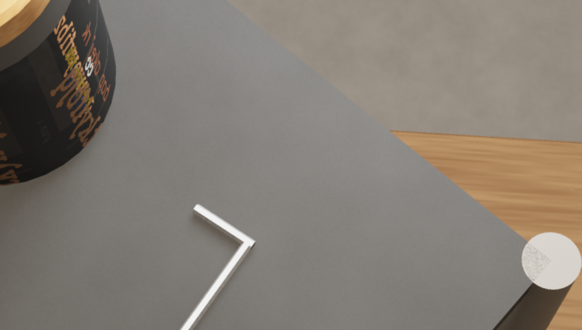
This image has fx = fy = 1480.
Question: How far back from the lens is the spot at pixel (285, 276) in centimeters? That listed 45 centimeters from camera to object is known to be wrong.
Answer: 50.5 centimeters

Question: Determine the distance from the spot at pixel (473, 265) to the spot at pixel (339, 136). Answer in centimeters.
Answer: 6.6 centimeters

